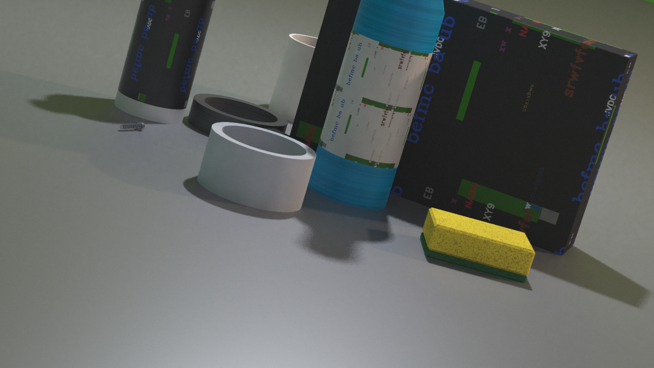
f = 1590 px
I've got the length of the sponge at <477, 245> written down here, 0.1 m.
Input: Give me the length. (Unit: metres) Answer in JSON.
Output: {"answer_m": 0.1}
